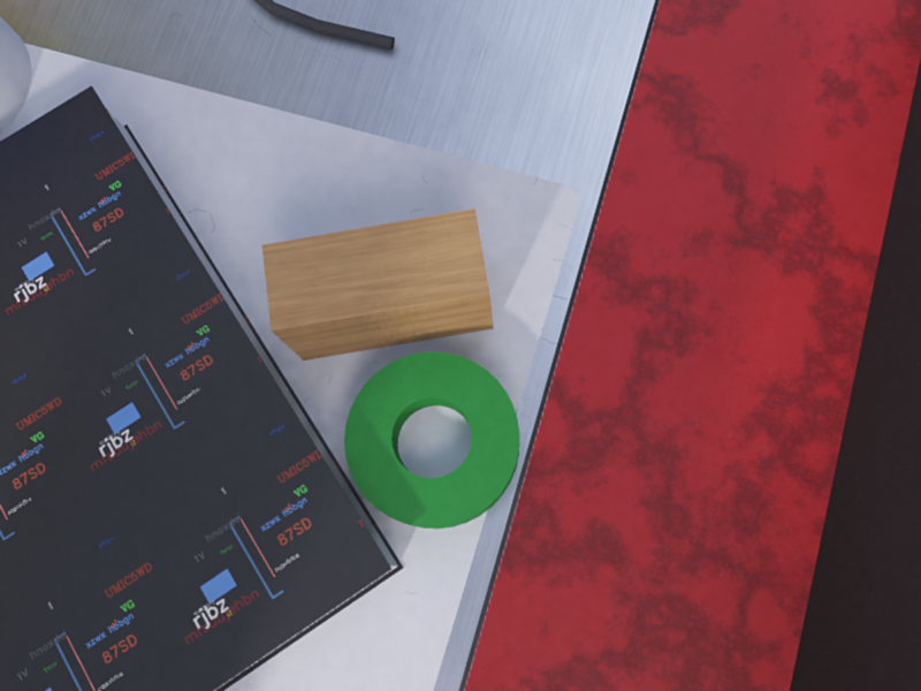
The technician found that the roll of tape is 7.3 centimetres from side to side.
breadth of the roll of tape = 7.3 centimetres
